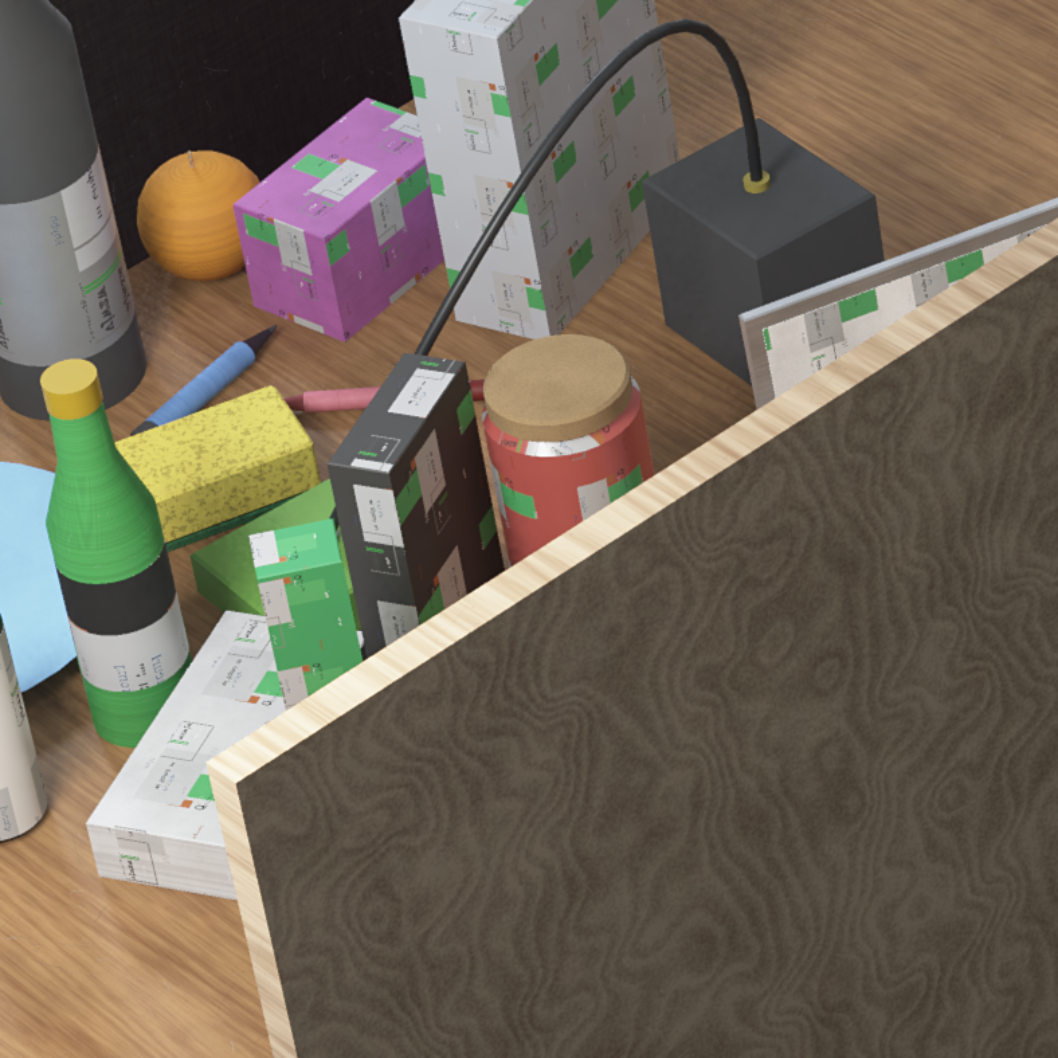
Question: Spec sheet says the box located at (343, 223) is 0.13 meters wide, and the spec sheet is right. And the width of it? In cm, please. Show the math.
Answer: Actual span ≈ 13.0 cm (your figure)
No estimate is needed, so the answer is 13.0 cm.
